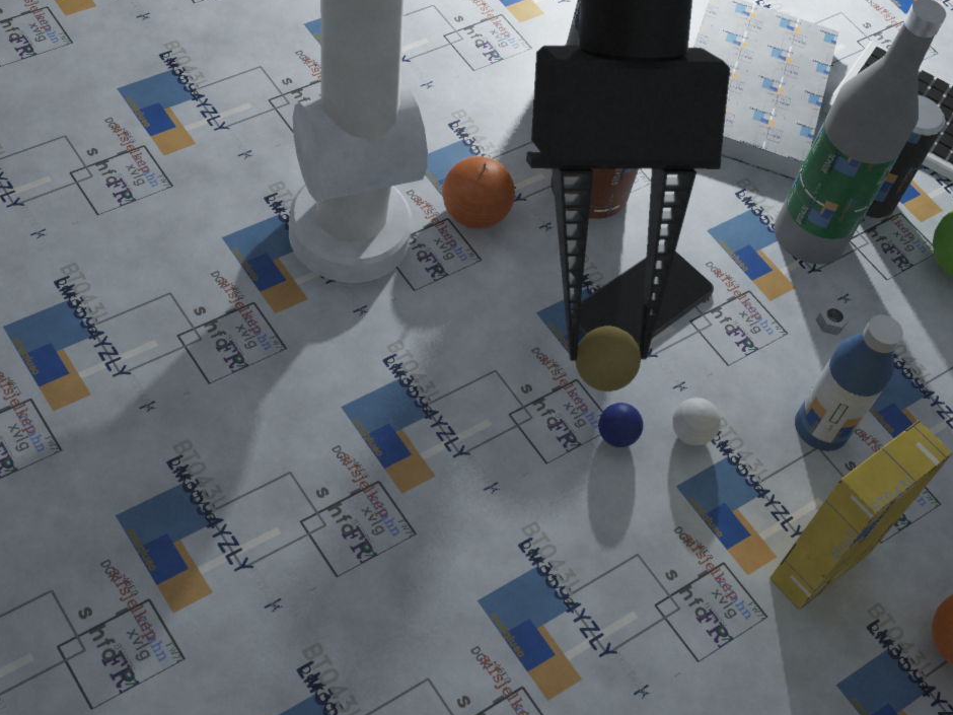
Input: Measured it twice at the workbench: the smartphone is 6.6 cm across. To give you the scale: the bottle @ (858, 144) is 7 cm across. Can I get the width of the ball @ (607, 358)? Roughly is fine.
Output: Roughly 4 cm
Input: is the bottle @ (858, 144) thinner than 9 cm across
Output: Yes
